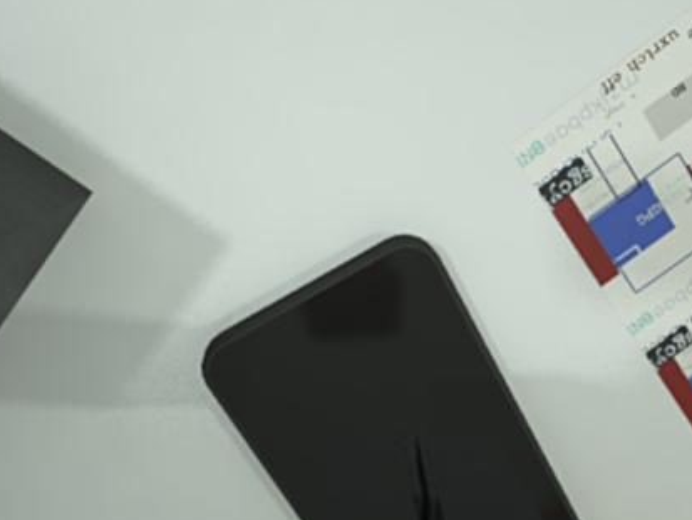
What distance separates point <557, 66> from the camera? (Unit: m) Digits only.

0.165

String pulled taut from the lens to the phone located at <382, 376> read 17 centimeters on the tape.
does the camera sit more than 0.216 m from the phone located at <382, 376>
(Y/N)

N

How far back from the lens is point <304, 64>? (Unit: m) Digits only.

0.157

